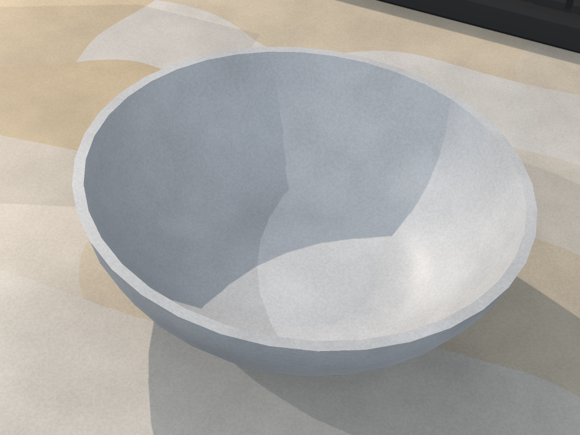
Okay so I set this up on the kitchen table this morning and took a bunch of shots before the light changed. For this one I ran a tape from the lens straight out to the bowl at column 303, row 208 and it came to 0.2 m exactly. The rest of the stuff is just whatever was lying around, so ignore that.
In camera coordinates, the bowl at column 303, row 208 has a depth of 0.2 m.
